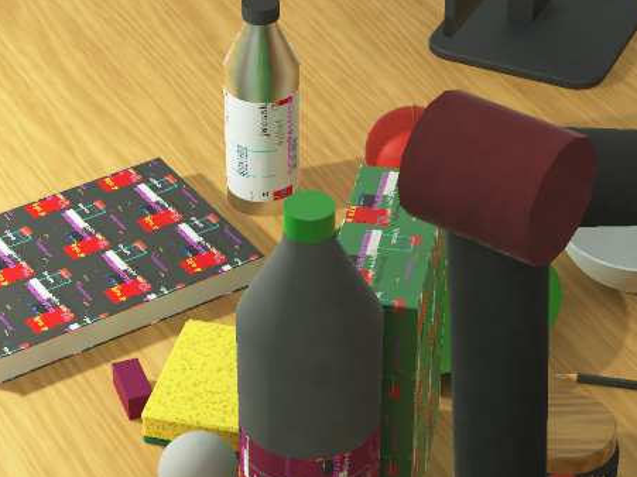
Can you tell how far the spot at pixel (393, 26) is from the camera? 193 centimetres
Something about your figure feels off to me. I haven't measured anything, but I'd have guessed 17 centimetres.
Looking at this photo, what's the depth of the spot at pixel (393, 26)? 193 centimetres
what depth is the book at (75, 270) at 157 centimetres
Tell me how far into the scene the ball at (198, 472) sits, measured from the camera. 135 centimetres
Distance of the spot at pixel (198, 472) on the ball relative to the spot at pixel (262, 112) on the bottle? 37 centimetres
